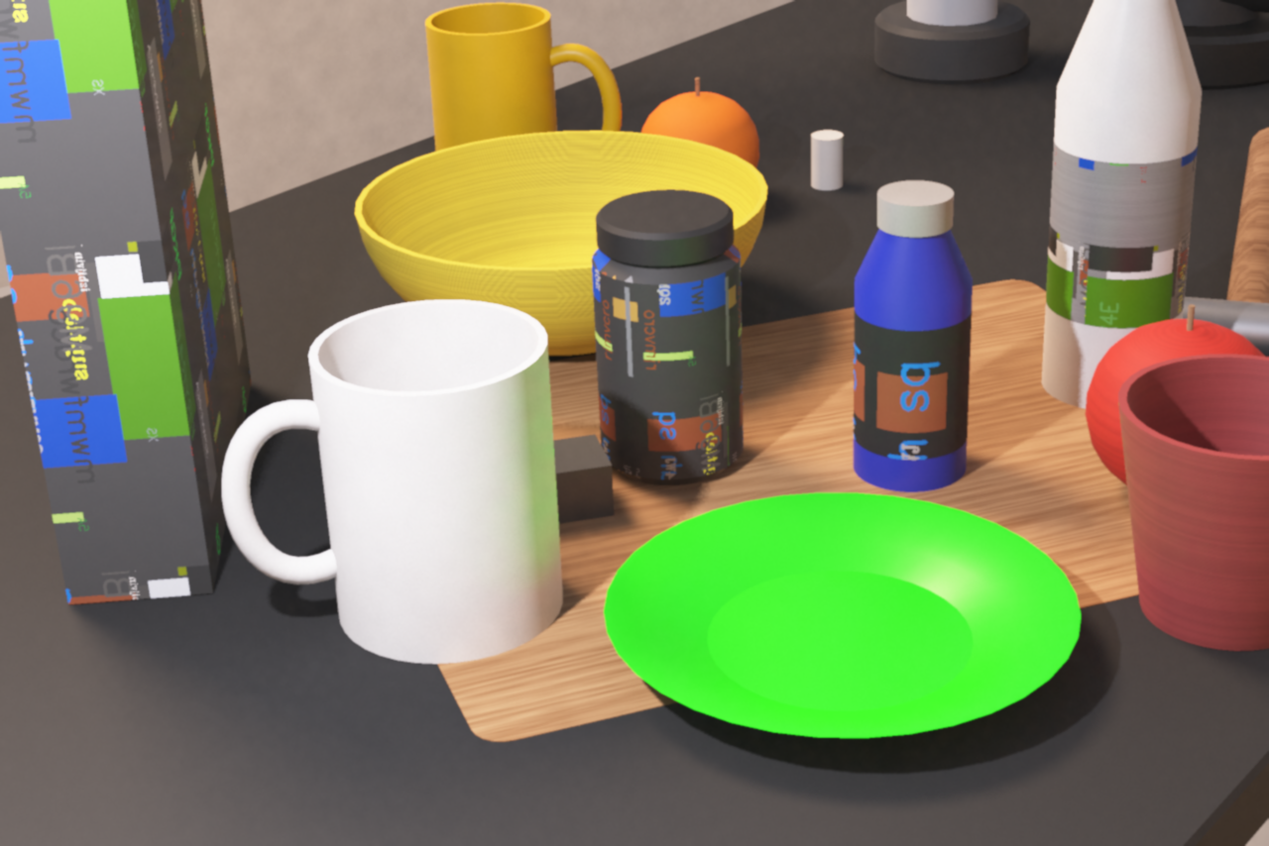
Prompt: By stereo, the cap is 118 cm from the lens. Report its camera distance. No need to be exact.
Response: In camera coordinates, the cap has a depth of 118 cm.

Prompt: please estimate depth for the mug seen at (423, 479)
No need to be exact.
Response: The distance from the camera to the mug seen at (423, 479) is 71 cm.

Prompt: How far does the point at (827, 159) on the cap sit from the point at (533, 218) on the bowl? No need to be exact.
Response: Measured in 3D, the distance from the point at (533, 218) on the bowl to the point at (827, 159) on the cap is 19 cm.

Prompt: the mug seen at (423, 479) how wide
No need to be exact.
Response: For the mug seen at (423, 479), the width is 12 cm.

